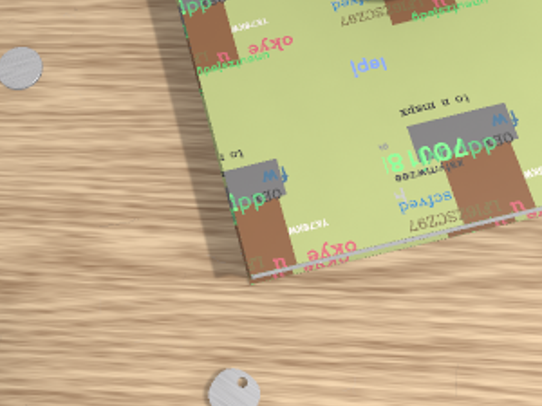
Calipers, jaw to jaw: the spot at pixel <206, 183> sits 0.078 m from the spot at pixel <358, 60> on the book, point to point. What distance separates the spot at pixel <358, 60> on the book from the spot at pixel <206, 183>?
0.078 m.
